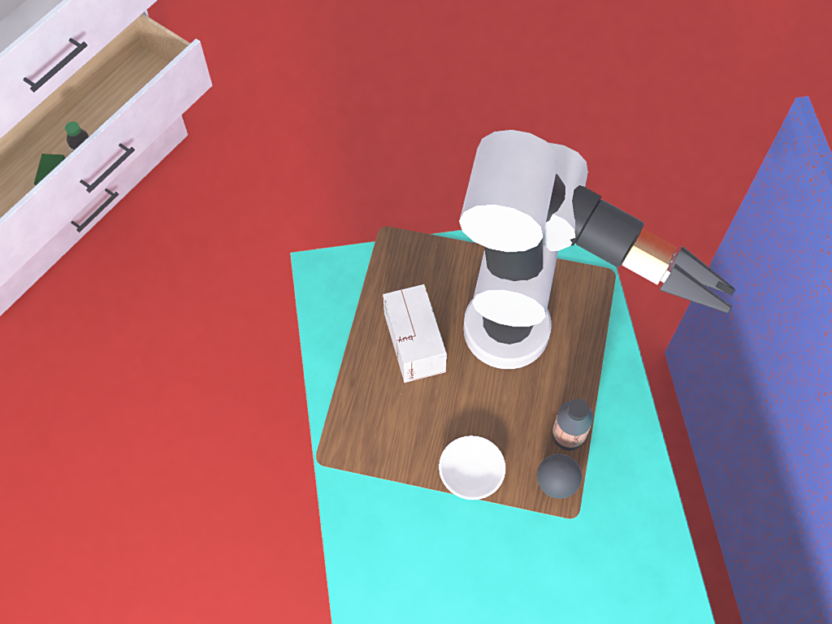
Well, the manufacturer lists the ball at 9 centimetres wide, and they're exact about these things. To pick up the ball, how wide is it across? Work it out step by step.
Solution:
Actual size ≈ 9.0 cm, as given
So the width is 9.0 cm.
